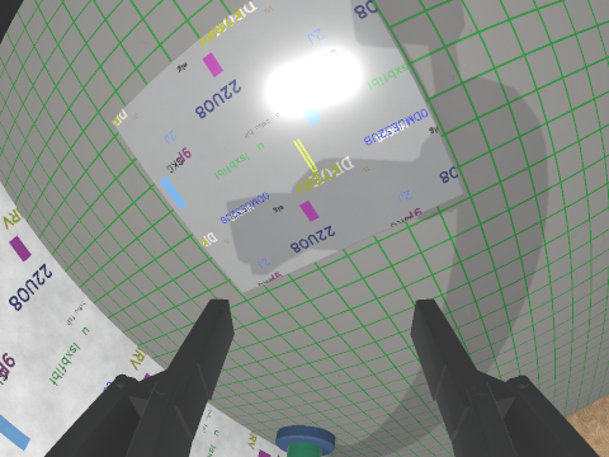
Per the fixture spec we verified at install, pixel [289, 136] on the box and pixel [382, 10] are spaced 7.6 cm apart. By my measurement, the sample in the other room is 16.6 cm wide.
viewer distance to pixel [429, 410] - 25.6 cm.
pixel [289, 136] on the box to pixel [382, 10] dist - 7.6 cm.
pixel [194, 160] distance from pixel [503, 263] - 17.5 cm.
